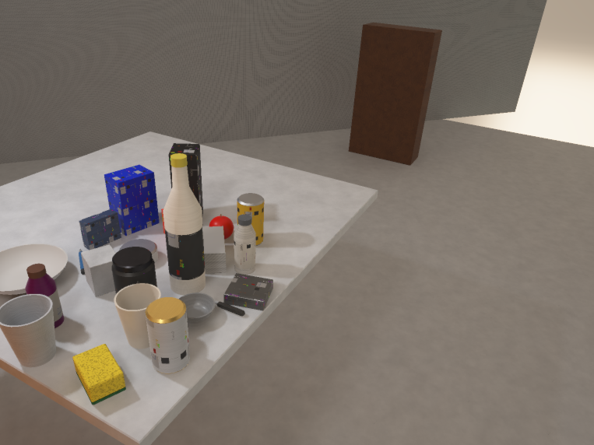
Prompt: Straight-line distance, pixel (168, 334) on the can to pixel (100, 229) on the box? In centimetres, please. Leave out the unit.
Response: 47.9

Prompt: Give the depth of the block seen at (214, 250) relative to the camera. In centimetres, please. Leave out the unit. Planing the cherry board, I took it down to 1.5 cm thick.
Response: 106.3

